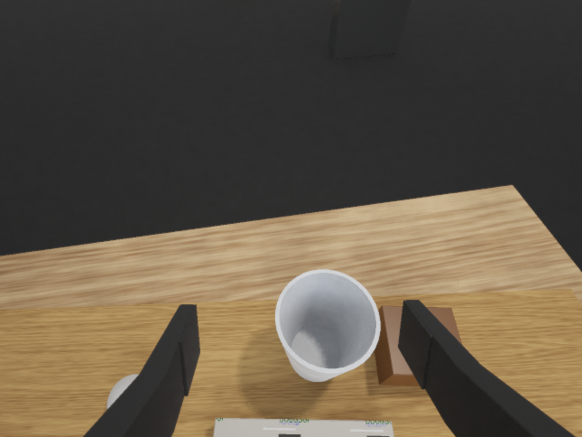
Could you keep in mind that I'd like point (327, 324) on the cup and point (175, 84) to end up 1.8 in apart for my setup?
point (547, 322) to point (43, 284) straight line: 21.6 in.
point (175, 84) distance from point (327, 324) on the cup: 76.8 in.
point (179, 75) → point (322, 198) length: 49.6 in.
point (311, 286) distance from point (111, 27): 111.3 in.
